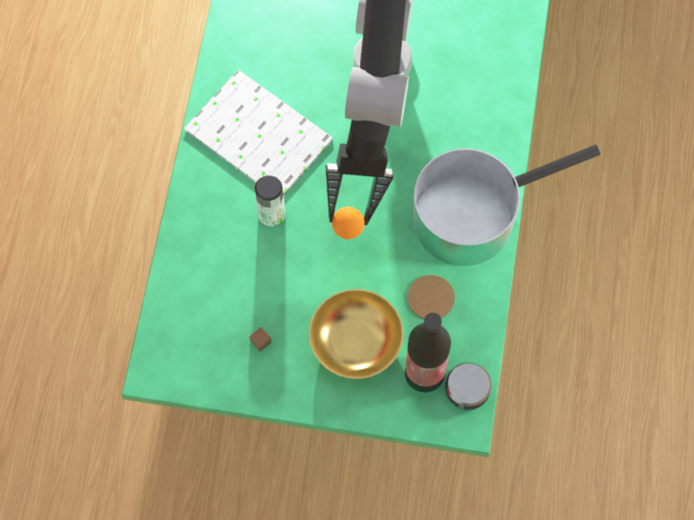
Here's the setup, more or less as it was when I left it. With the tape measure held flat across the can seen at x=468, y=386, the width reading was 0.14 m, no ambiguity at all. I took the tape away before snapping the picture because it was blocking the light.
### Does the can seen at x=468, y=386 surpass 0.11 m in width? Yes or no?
yes

